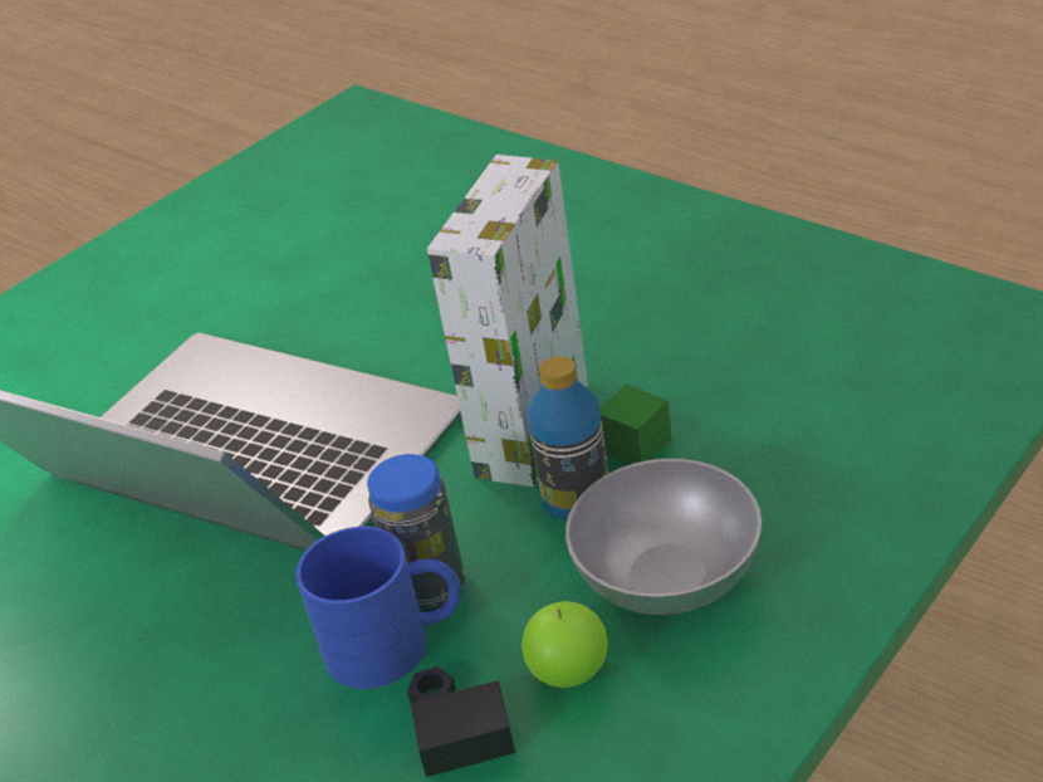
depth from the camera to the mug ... 1123mm
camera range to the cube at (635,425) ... 1326mm
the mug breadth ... 121mm
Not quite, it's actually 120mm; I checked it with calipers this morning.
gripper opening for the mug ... 120mm
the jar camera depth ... 1148mm
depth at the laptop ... 1413mm
